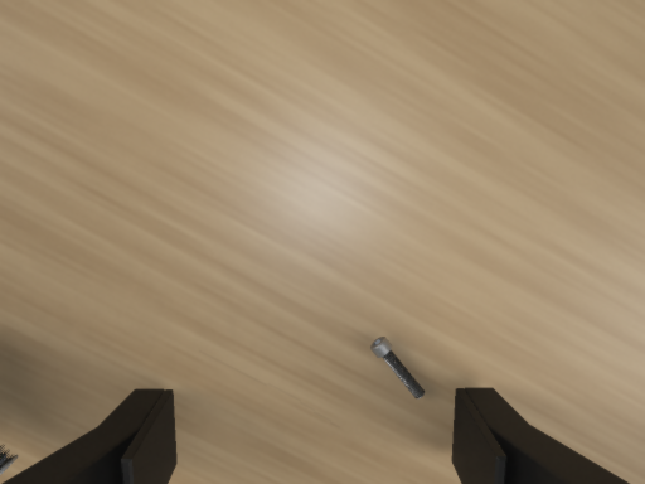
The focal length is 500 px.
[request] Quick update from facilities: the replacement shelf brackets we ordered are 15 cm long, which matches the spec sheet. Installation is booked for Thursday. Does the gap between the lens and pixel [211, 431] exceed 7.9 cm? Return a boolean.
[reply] True
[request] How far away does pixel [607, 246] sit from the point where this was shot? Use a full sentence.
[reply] Measured from the camera, pixel [607, 246] is 12 cm away.
